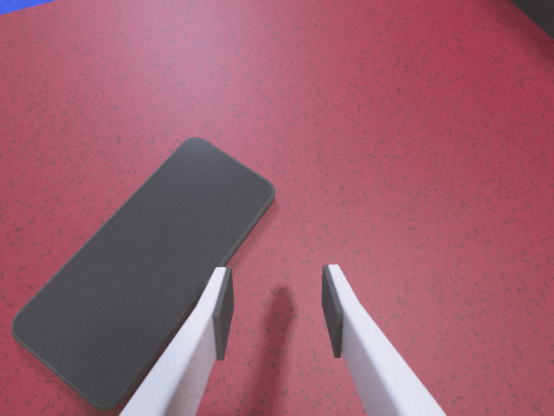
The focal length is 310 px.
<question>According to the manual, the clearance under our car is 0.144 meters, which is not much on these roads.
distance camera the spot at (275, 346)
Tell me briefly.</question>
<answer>Approximately 0.165 meters.</answer>
